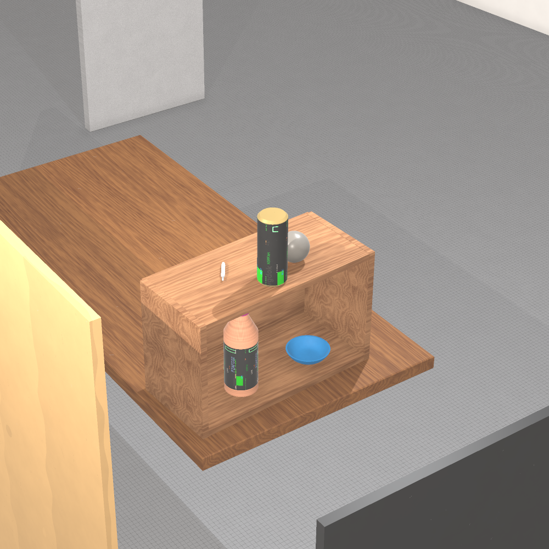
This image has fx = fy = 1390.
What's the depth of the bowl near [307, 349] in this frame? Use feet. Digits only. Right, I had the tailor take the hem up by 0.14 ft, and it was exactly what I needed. 8.7
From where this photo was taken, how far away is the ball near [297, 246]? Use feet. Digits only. 8
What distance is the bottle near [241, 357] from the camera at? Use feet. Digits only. 8.1
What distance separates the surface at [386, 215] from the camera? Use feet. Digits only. 15.4
